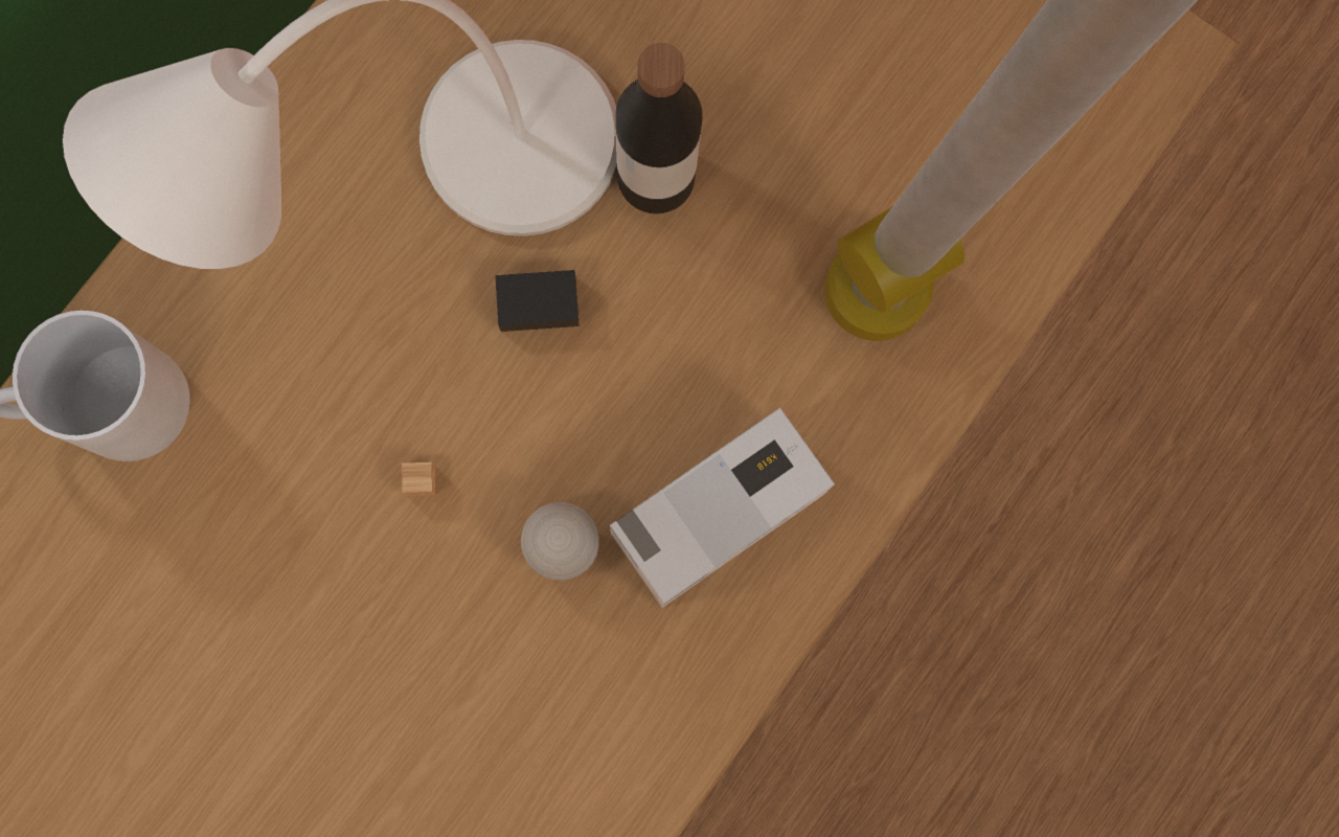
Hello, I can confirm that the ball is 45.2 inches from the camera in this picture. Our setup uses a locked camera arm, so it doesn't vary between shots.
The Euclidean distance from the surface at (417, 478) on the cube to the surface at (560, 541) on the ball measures 4.8 inches.
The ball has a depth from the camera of 45.2 inches.
